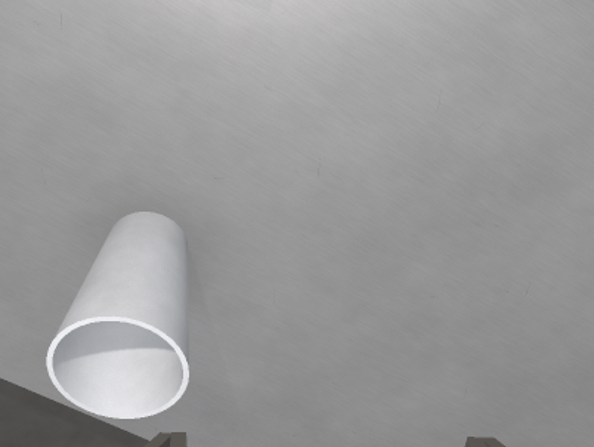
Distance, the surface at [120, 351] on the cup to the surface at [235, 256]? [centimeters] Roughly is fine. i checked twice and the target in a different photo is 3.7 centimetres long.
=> Approx. 10 centimetres.
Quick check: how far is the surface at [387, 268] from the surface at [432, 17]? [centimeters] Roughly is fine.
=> Approx. 17 centimetres.
